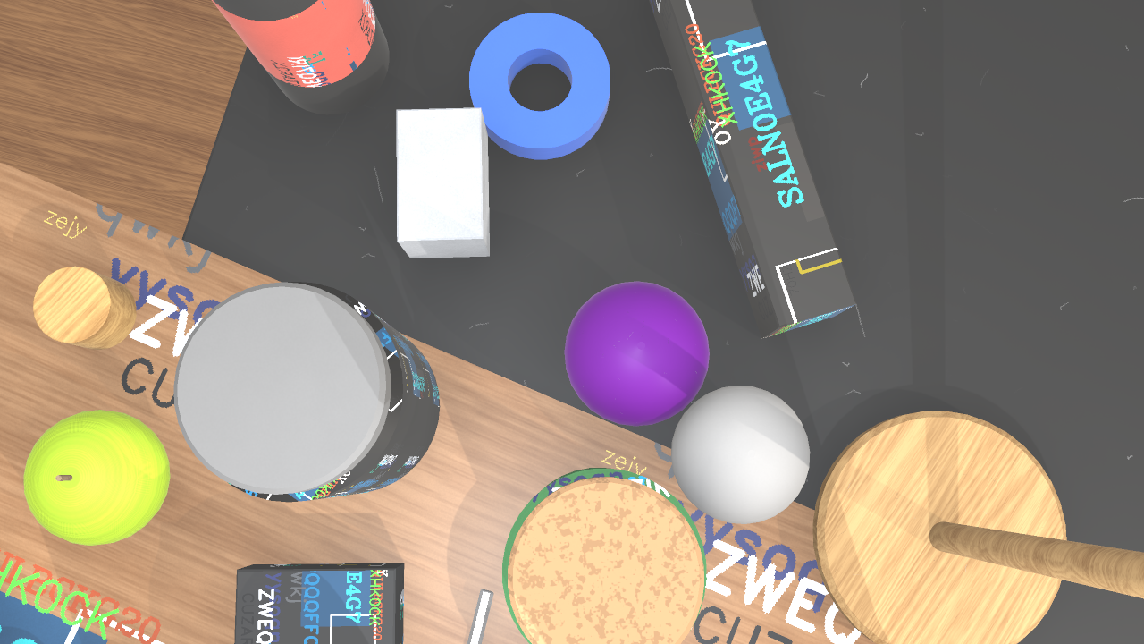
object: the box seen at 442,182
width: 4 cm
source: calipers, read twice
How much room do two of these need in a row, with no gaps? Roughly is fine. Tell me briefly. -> It works out to 8 cm.
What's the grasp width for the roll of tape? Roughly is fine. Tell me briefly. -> For the roll of tape, the width is 7 cm.
